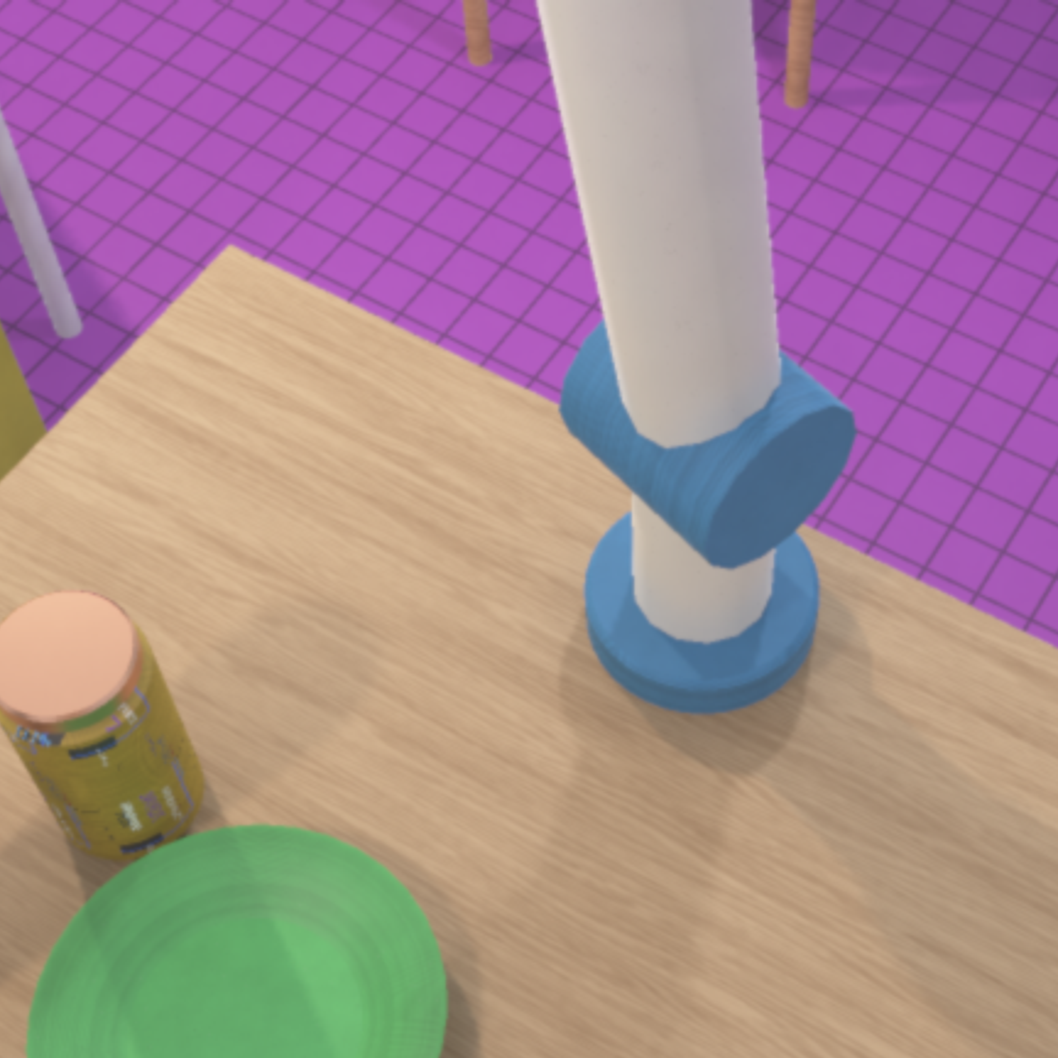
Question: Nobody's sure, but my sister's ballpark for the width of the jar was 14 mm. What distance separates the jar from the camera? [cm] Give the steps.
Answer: Real size ≈ 7.5 cm
Endpoints: (22, 760), (167, 687)
Size in pixels = √((167 - 22)² + (760 - 687)²) = 162 px
Focal length ≈ 1980 px
Depth = focal length × real size / size in pixels = 1980 × 7.5 / 162 = 91.7 cm
